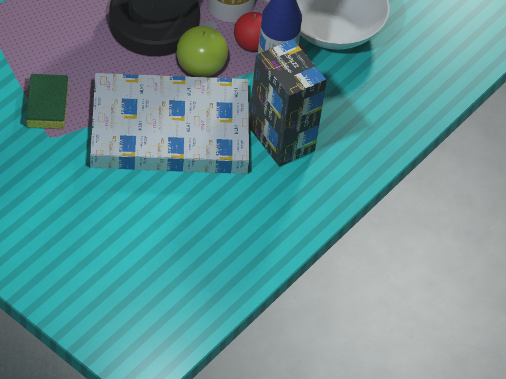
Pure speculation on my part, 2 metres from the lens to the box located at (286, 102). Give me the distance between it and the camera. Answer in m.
~2.51 metres
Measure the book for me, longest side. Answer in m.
~0.23 metres
